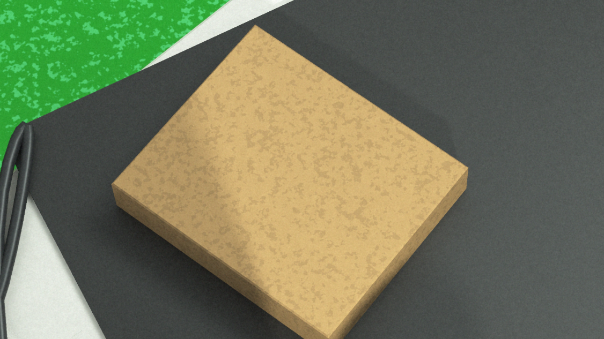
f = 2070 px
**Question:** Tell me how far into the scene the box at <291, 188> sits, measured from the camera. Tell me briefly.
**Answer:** 101.9 cm from the camera.

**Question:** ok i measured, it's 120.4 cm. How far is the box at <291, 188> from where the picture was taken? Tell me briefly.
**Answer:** Depth: 120.4 cm.

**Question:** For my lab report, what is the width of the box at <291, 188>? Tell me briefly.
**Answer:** 16.2 cm wide.

